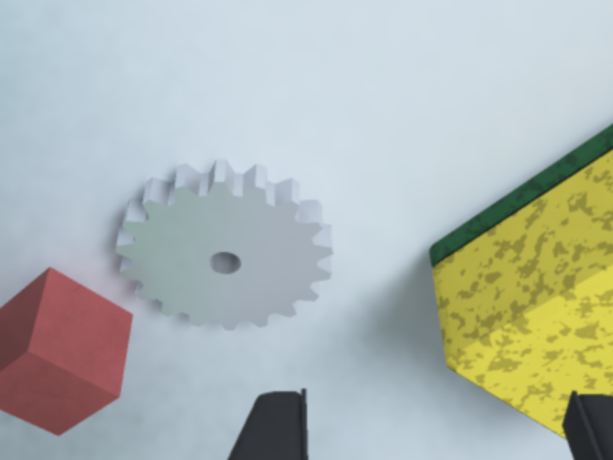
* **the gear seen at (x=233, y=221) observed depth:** 8 in
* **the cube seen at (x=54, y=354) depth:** 8 in
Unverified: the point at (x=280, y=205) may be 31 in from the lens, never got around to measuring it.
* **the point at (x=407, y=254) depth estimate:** 8 in
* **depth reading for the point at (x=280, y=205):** 8 in
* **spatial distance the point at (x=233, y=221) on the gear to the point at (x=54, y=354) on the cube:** 2 in
